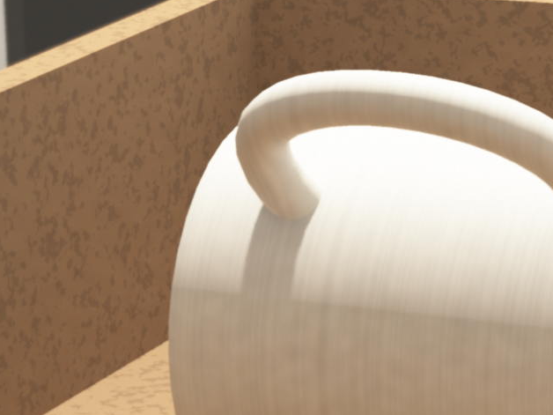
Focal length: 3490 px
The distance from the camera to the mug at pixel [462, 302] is 618 millimetres.
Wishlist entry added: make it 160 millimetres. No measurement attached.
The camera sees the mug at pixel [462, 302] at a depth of 618 millimetres.
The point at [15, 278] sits 717 millimetres from the camera.
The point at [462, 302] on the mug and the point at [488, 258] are 9 millimetres apart.
